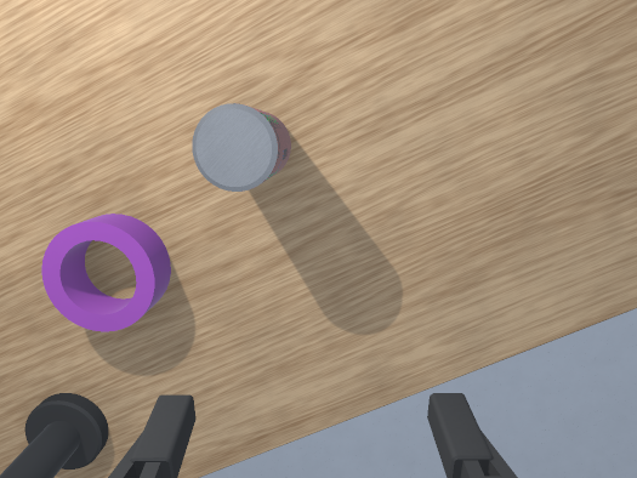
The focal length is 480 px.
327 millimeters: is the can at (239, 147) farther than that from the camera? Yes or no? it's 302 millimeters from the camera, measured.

no

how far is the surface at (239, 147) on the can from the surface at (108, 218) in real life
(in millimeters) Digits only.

158

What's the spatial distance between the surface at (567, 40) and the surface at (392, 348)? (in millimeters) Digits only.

285

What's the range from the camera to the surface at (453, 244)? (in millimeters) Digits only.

412

